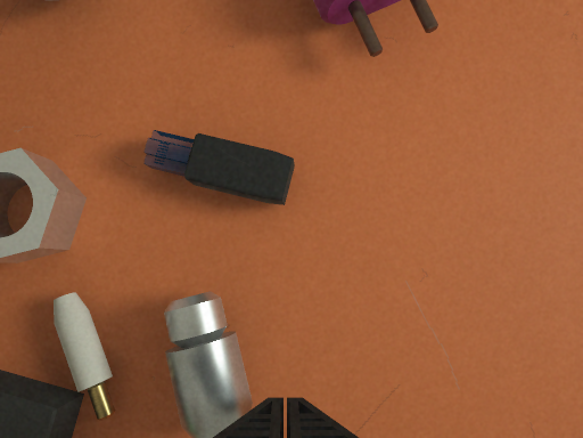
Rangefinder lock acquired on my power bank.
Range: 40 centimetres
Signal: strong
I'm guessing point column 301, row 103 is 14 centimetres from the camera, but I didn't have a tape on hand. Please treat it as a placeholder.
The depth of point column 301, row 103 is 15 centimetres.
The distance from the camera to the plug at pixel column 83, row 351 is 13 centimetres.
